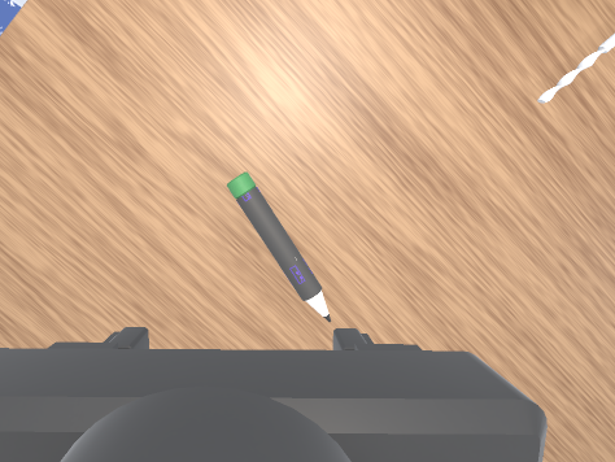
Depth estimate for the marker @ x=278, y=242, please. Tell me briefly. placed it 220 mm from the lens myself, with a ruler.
Depth: 220 mm.
